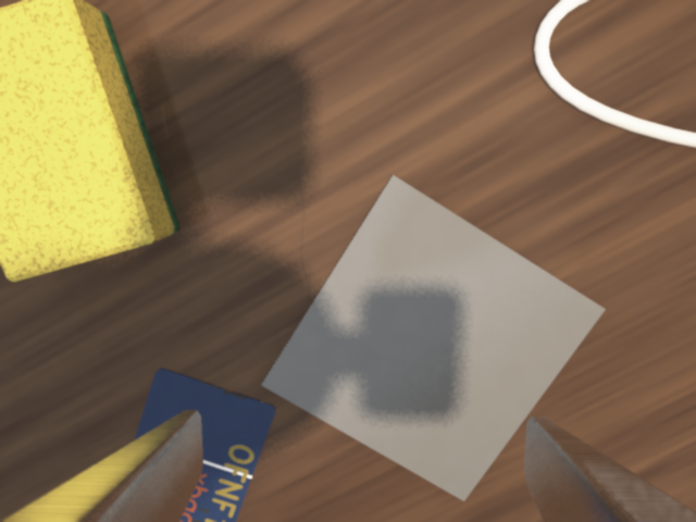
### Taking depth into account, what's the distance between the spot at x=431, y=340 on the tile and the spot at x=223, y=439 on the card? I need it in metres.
0.1 metres

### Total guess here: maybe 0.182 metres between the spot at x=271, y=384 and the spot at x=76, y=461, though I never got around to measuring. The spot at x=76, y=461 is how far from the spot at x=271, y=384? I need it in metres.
0.095 metres

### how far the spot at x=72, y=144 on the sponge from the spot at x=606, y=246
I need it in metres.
0.205 metres

